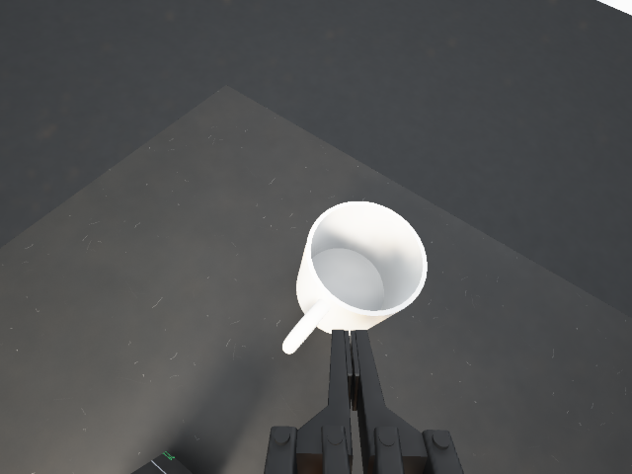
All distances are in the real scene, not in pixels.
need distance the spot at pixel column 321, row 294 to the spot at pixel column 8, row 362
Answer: Close to 230 mm.
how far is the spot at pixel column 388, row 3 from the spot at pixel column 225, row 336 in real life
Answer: I'd say 2808 mm.
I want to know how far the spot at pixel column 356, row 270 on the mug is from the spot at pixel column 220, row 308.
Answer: The distance is about 125 mm.
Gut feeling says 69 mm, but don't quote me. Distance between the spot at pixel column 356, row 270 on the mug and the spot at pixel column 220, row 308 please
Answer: 125 mm
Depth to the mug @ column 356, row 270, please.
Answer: 273 mm.
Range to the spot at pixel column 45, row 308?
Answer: 226 mm, roughly.
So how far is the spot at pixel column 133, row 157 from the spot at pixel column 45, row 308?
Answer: Around 158 mm, point to point.
